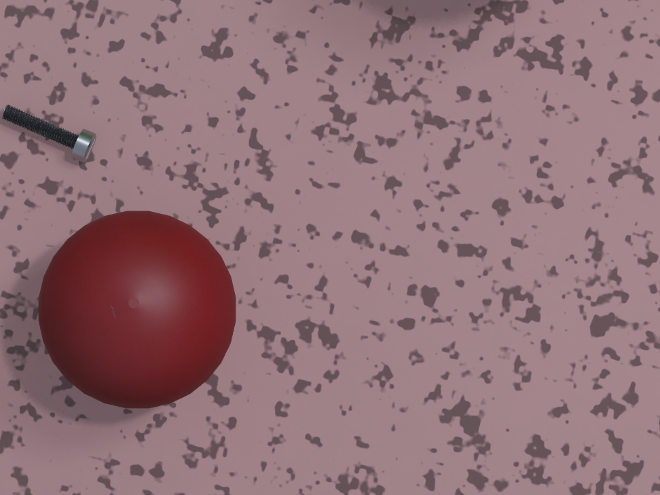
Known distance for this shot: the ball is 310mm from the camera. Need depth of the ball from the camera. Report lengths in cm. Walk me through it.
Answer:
Distance from the camera = 31.0 cm, as given
Answer: 31.0 cm
